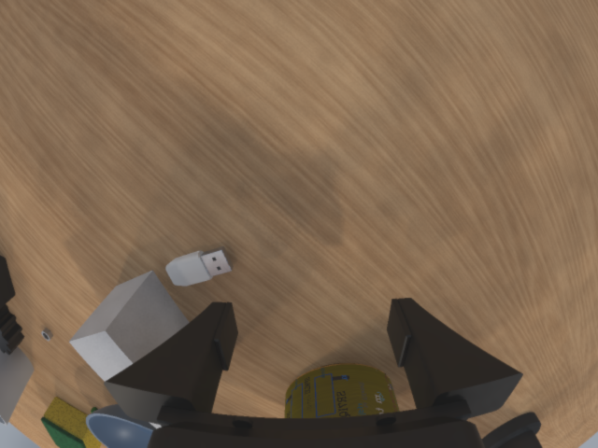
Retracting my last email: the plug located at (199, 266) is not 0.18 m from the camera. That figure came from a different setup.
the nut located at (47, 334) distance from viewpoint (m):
0.167
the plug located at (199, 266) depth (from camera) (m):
0.136
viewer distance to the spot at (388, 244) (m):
0.139
